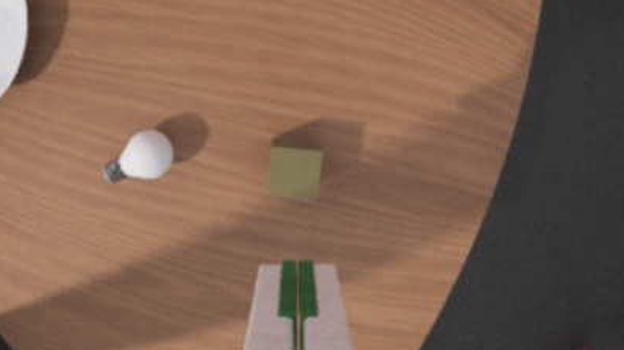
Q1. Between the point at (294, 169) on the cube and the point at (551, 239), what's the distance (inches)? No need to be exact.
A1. 58 in

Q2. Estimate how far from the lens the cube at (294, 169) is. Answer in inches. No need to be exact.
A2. 9 in

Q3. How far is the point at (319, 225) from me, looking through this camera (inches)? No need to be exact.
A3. 11 in

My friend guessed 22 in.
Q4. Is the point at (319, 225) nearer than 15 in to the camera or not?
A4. yes

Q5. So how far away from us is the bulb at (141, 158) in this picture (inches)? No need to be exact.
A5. 8 in

